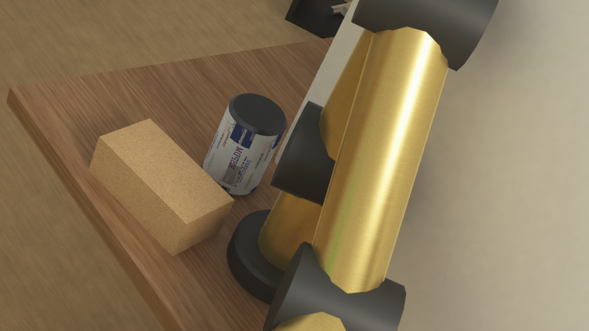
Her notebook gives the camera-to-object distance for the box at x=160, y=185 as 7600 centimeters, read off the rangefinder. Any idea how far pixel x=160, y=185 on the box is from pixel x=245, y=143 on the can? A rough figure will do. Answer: 12 centimeters
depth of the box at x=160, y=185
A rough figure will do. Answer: Roughly 102 centimeters. The 7600 centimeters figure must have the wrong number or unit.
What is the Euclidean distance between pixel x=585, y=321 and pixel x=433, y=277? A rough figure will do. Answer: 20 centimeters
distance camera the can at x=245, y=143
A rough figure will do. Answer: 108 centimeters
